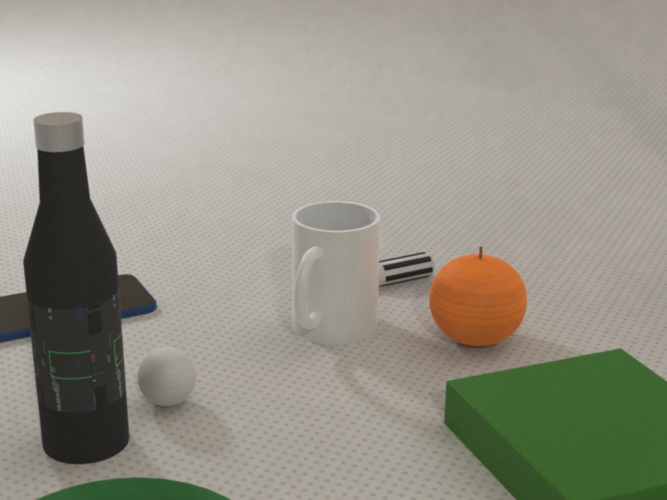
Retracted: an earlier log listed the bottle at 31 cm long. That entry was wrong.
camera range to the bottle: 70 cm
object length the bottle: 24 cm
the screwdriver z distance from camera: 101 cm
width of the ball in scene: 4 cm
